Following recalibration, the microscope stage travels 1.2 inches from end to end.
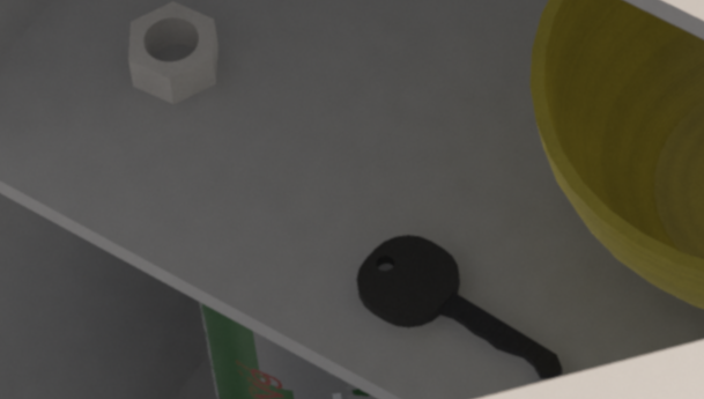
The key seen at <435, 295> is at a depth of 38.4 inches.
